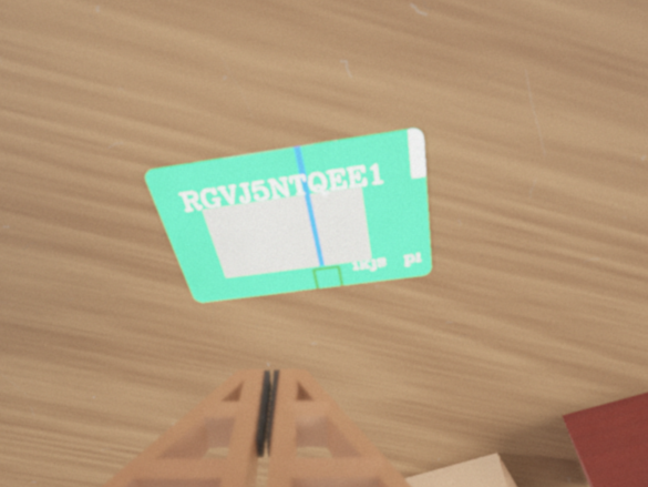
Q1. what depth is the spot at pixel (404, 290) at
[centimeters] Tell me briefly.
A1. About 18.4 centimetres from the camera.

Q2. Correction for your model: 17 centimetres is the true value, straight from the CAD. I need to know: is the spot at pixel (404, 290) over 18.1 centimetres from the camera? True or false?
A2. false

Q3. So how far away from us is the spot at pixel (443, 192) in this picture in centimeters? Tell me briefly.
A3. The depth is 15 centimetres.

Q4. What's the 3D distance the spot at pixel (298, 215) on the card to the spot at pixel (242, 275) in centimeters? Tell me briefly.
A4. Straight line: 3 centimetres.

